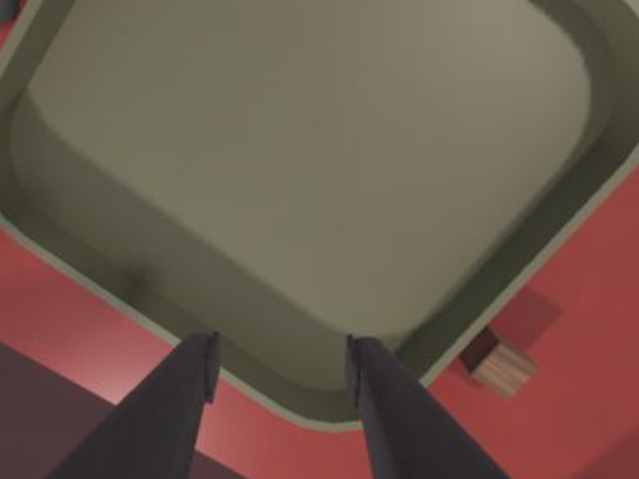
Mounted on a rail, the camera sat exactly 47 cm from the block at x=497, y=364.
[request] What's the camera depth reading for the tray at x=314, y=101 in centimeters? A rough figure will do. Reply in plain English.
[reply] That's 43 cm.
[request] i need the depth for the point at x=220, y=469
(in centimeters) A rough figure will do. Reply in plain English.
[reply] 194 cm.
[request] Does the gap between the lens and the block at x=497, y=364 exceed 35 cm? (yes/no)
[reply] Yes
